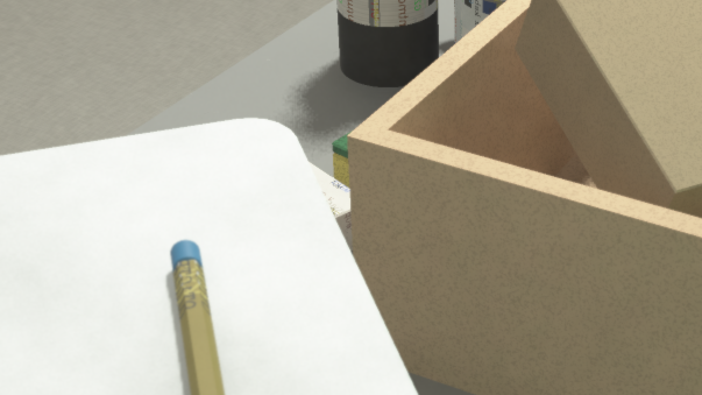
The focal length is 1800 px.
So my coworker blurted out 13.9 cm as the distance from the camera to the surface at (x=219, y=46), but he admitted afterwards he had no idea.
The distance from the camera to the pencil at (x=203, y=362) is 46.9 cm.
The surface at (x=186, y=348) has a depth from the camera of 47.9 cm.
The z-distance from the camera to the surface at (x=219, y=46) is 248.9 cm.
